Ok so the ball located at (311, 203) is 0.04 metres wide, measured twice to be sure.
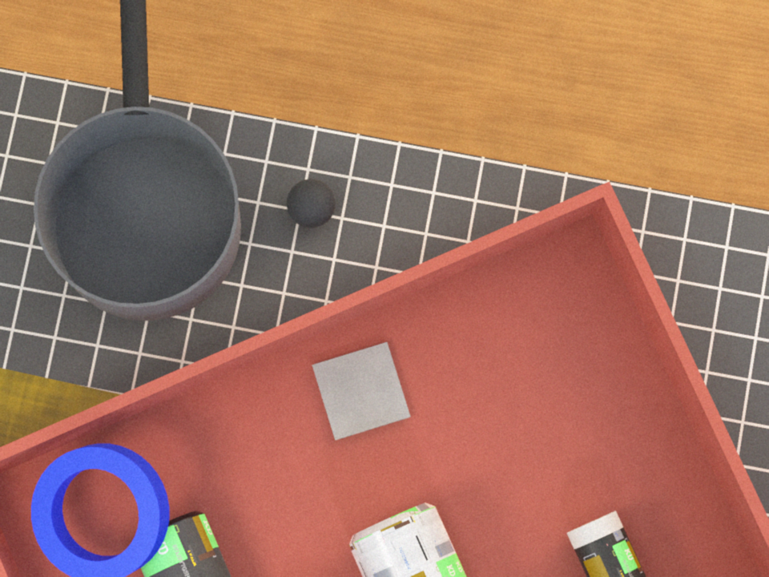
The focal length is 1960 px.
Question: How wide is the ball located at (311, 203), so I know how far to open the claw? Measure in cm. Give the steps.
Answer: Real span ~ 4.0 cm (as stated)
Answer: 4.0 cm
